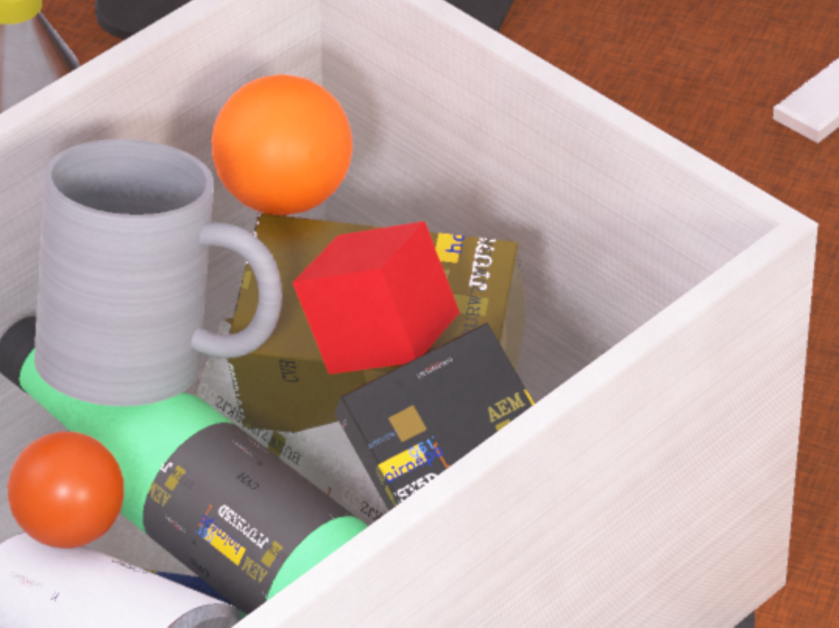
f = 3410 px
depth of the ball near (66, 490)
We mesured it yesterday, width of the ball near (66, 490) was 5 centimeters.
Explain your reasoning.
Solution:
Actual size = 5.0 cm (from the question)
Edge pixels: (8, 490), (123, 490)
Size in pixels = 123 − 8 = 115 px
Depth = focal length × actual size / size in pixels = 3410 × 5.0 / 115 = 148.3 cm
